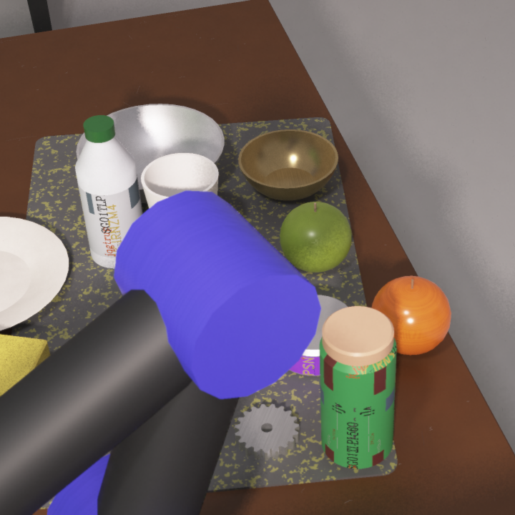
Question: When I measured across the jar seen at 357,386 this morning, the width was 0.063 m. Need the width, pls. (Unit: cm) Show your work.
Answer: Real size = 6.3 cm, as given
So the width is 6.3 cm.
